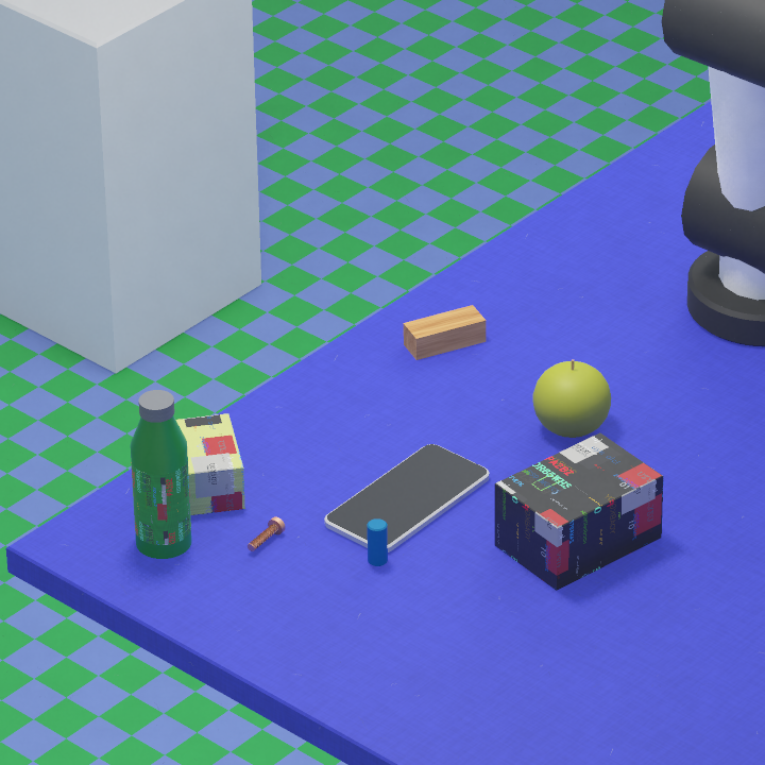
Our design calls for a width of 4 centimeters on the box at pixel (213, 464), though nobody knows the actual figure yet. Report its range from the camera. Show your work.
Physical size ≈ 4.6 cm
Edge pixels: (189, 467), (240, 459)
Apparent size = √((240 - 189)² + (467 - 459)²) = 52 px
Focal length ≈ 4140 px
Distance = focal length · physical size / apparent size = 4140 · 4.6 / 52 = 366.2 cm
